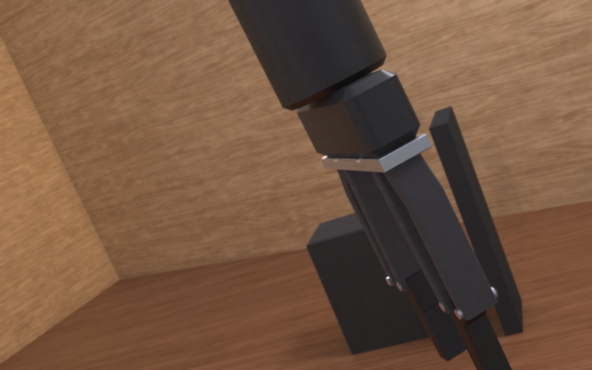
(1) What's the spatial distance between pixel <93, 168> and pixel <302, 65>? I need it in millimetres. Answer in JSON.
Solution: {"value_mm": 3775}
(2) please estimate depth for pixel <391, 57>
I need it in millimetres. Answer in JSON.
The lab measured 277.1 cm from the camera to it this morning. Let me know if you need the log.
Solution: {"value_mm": 2771}
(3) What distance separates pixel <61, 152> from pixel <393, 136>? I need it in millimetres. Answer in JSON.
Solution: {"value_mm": 3945}
